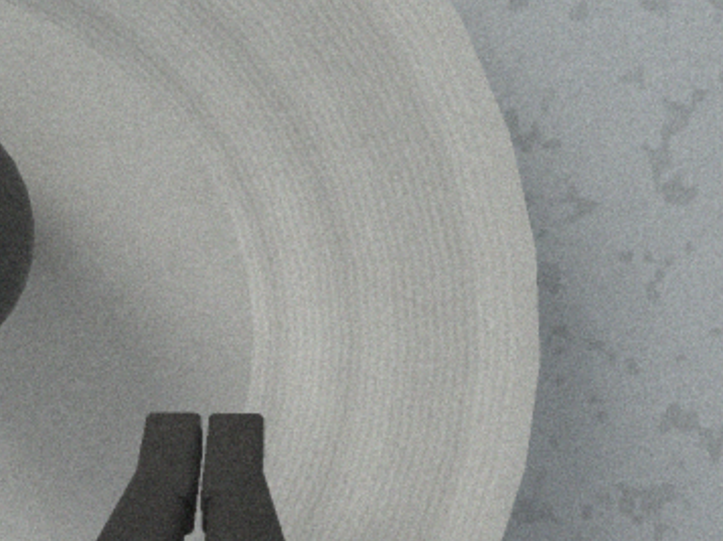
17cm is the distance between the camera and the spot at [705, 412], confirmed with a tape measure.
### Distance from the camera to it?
17cm from the camera.

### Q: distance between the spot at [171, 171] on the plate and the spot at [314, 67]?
It comes to 3cm.

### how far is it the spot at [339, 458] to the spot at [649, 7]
I get 9cm.

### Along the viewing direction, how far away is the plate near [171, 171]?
The depth is 15cm.

